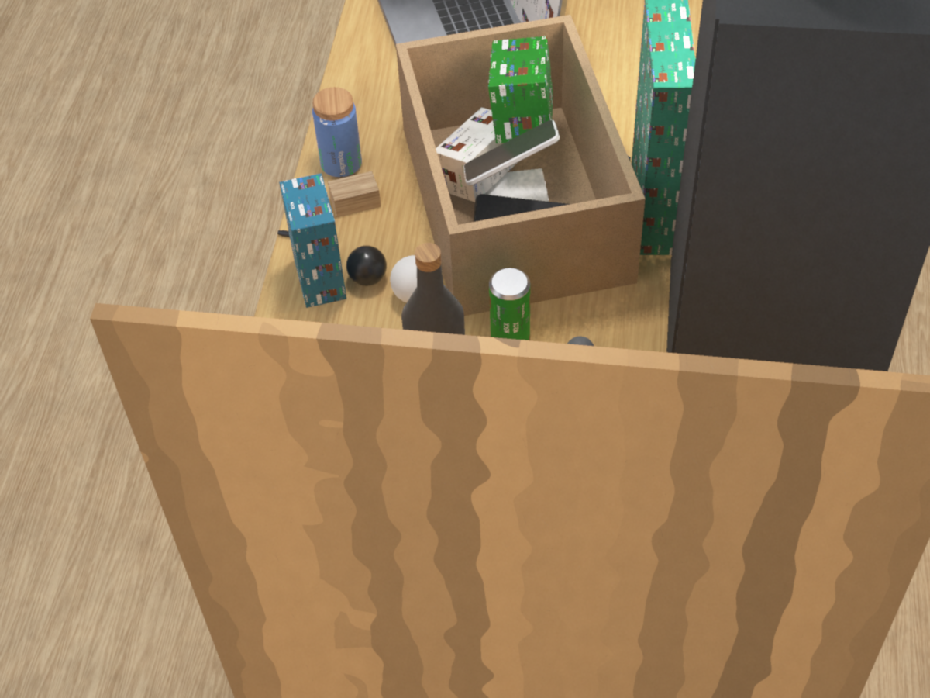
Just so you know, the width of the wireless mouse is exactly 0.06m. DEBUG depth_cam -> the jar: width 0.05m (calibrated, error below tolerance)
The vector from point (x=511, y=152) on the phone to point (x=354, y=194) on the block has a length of 0.21m.
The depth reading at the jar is 1.68m.
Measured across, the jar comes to 0.05m.
